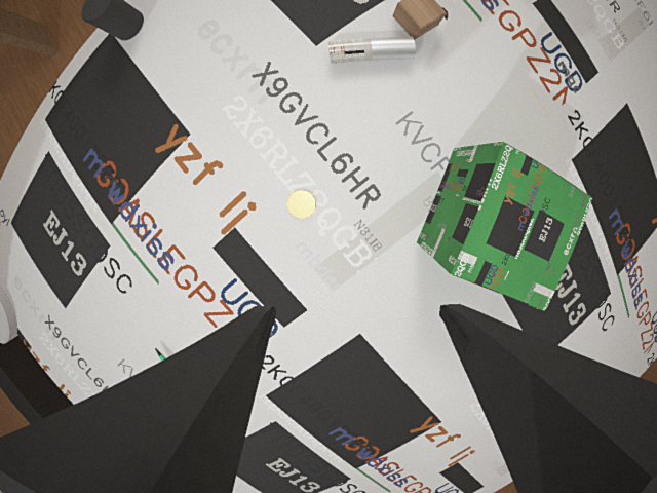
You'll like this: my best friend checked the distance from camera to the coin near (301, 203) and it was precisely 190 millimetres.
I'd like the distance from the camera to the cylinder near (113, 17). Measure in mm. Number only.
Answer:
135
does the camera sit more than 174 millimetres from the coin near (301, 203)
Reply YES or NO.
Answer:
YES.
